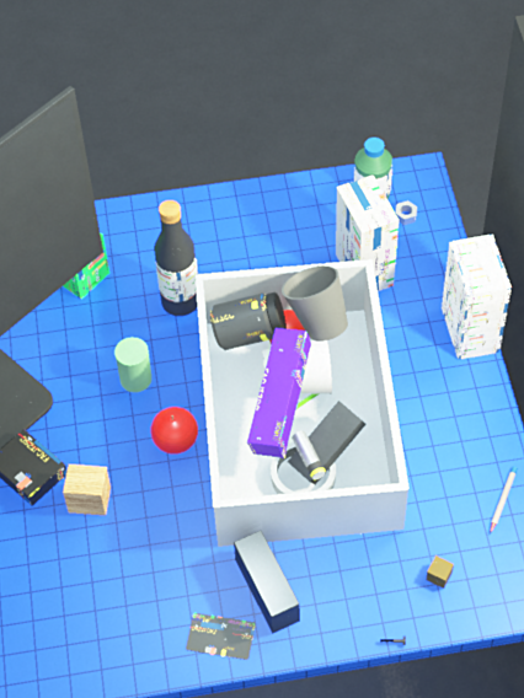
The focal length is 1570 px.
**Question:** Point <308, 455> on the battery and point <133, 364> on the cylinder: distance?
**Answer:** A string stretched from point <308, 455> on the battery to point <133, 364> on the cylinder would measure 0.29 meters.

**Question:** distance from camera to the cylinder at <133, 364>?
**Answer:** The distance between the lens and the cylinder at <133, 364> is 2.27 meters.

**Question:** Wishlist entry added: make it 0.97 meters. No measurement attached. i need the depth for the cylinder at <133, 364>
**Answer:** The cylinder at <133, 364> sits 2.27 meters from the camera.

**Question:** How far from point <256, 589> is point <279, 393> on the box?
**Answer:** The segment joining point <279, 393> on the box and point <256, 589> has a length of 0.27 meters.

